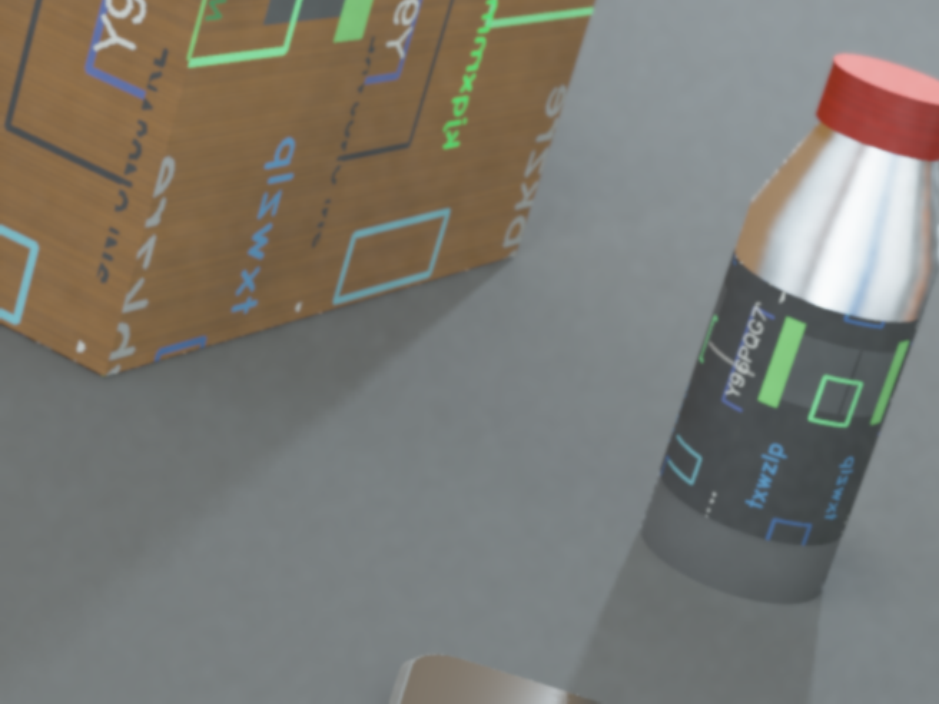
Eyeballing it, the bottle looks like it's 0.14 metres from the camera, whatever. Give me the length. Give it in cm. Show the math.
Distance from the camera ~ 60.5 cm
Opposite edges: (719, 590), (904, 67)
Size in the image = sqrt((904 - 719)**2 + (590 - 67)**2) = 555 px
Focal length ~ 2730 px
Physical size = distance from the camera * size in the image / focal length = 60.5 * 555 / 2730 = 12.3 cm
